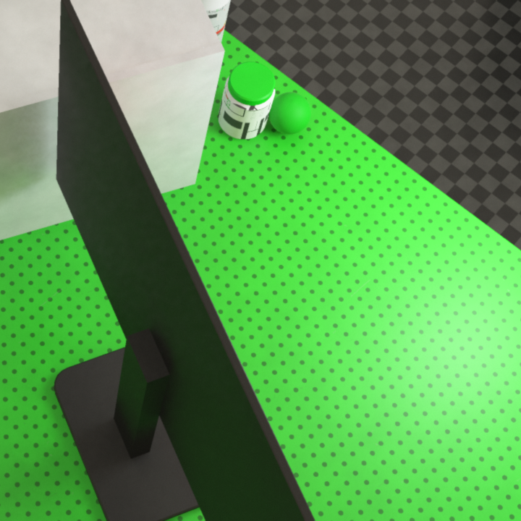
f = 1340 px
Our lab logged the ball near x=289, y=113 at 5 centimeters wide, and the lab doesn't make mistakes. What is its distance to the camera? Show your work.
Real span = 5.0 cm (your figure)
Endpoints: (271, 107), (309, 119)
Span in pixels = sqrt((309 - 271)^2 + (119 - 107)^2) = 40 px
Distance = focal length * real span / span in pixels = 1340 * 5.0 / 40 = 167.5 cm
